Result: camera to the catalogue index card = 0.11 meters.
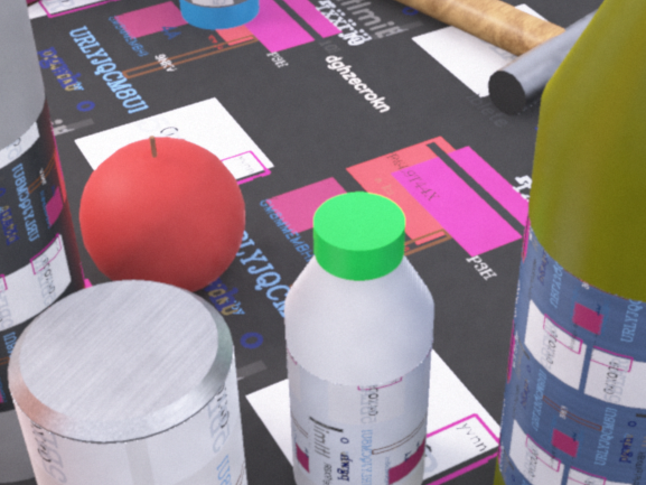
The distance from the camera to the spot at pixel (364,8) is 0.742 meters.
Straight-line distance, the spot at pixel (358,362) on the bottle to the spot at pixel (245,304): 0.157 meters.
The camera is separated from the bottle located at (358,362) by 0.387 meters.
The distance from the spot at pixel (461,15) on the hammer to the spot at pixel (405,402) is 0.353 meters.
